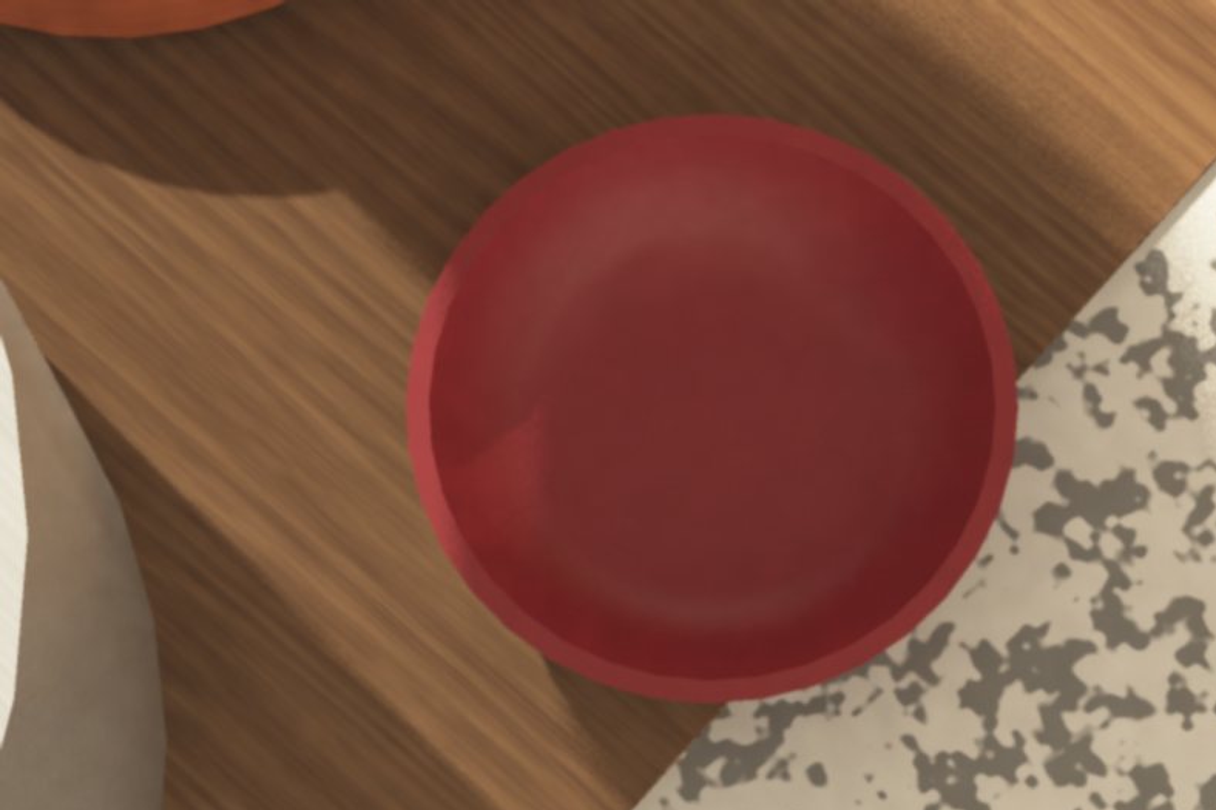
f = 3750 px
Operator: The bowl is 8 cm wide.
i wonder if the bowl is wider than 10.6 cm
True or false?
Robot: false
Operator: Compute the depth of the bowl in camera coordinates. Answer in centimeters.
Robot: 50.8 cm
